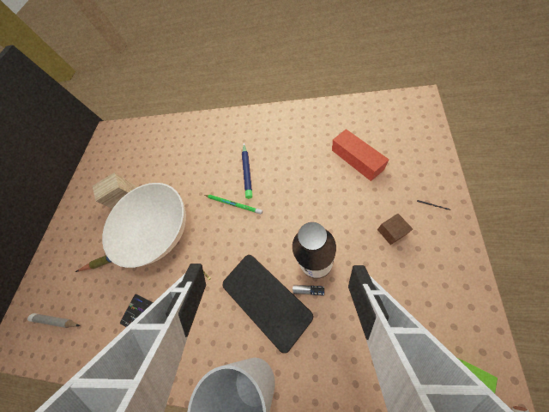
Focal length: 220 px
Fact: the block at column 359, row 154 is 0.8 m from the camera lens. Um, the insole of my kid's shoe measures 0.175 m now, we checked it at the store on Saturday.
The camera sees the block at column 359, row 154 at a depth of 0.8 m.
